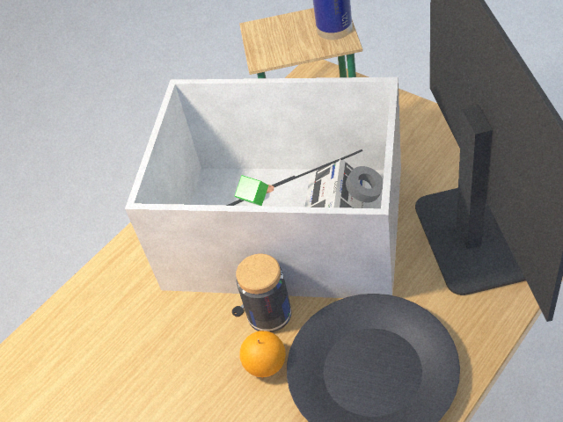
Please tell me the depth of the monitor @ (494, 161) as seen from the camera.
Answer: About 113.7 cm.
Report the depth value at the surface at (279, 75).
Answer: About 286.9 cm.
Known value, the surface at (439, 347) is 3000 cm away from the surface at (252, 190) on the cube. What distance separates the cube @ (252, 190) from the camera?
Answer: About 126.7 cm.
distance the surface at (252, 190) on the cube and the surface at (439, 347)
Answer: It looks closer to 38.6 cm, so I'd double-check that 3000 cm.
